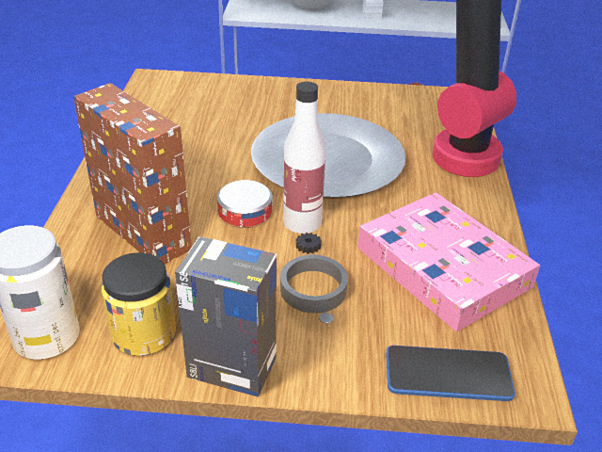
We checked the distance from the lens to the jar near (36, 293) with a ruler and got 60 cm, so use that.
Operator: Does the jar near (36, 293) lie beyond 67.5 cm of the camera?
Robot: Nope.
